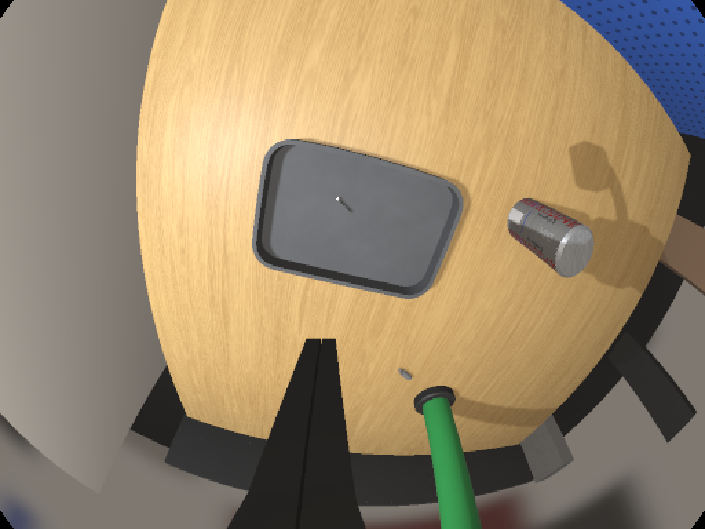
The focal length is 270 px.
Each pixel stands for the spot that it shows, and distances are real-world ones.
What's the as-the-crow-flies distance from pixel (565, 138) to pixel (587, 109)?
7.7 cm

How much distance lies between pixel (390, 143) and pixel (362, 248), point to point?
14 cm

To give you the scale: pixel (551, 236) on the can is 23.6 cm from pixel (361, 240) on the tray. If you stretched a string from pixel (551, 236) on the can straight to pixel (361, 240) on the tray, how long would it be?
23.6 cm

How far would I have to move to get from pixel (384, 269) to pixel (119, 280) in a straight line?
60.7 cm

